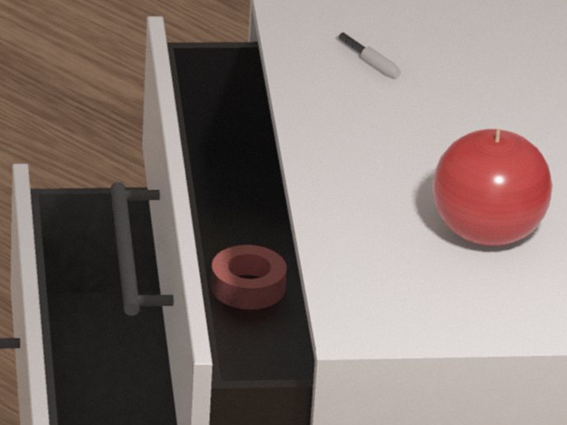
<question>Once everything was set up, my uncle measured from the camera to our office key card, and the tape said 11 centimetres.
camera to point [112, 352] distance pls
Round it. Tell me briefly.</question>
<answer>297 centimetres.</answer>
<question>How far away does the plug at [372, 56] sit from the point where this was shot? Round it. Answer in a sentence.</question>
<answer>The plug at [372, 56] sits about 283 centimetres away.</answer>
